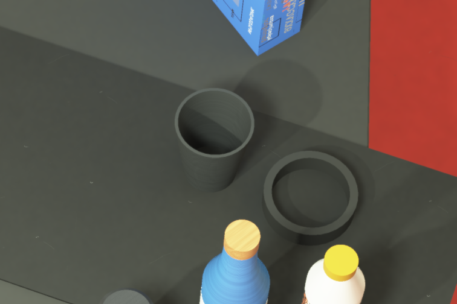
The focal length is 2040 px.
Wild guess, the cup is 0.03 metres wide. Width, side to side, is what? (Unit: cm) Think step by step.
Depth ≈ 192.4 cm
Edge pixels: (175, 124), (244, 152)
Apparent span = √((244 - 175)² + (152 - 124)²) = 74 px
True span = depth × apparent span / focal length = 192.4 × 74 / 2040 = 7.0 cm
